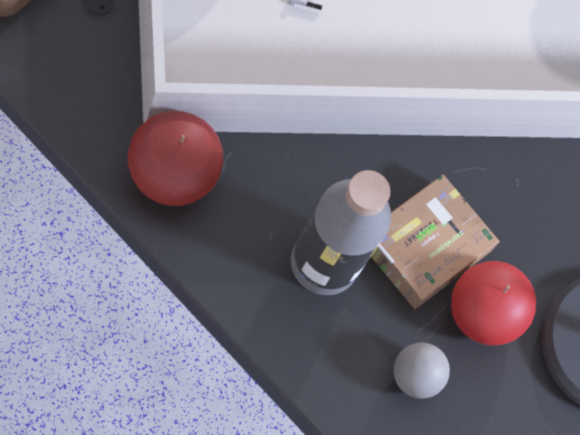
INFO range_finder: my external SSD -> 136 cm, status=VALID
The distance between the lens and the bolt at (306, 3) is 161 cm.
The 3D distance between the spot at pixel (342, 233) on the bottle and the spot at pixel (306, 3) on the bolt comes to 27 cm.
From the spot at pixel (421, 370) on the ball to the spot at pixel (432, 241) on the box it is 11 cm.
